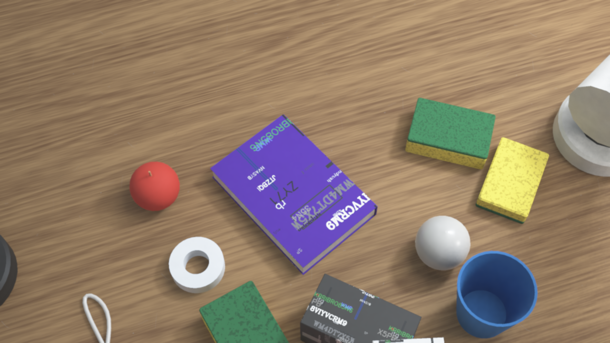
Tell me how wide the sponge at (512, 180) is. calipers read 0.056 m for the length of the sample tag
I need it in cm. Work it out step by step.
Distance from the camera ≈ 104.9 cm
Endpoints: (488, 171), (536, 189)
Span in the image = sqrt((536 - 488)^2 + (189 - 171)^2) = 51 px
Focal length ≈ 810 px
Real span = distance from the camera * span in the image / focal length = 104.9 * 51 / 810 = 6.6 cm
